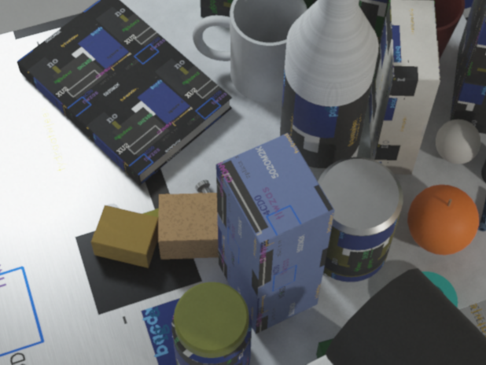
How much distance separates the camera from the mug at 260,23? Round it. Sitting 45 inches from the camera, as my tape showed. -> 45 inches
